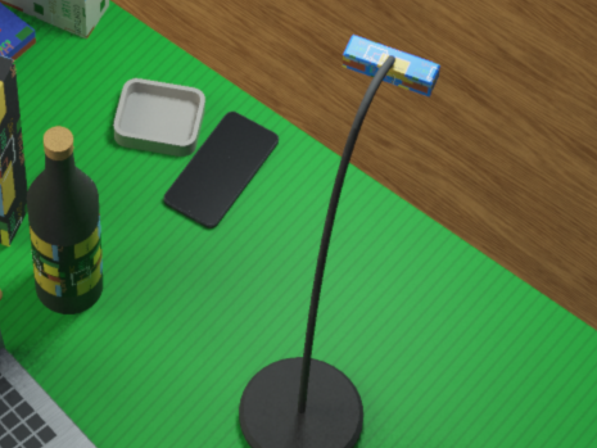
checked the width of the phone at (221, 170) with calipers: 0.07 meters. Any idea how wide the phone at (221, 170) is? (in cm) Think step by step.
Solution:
Actual span = 7.0 cm (your figure)
So the width is 7.0 cm.
